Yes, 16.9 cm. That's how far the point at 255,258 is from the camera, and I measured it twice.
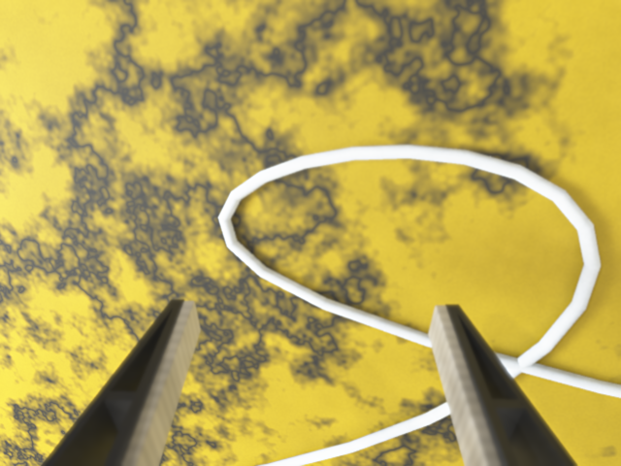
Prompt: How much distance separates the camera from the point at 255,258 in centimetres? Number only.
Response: 16.9

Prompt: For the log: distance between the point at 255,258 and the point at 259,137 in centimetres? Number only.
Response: 4.8

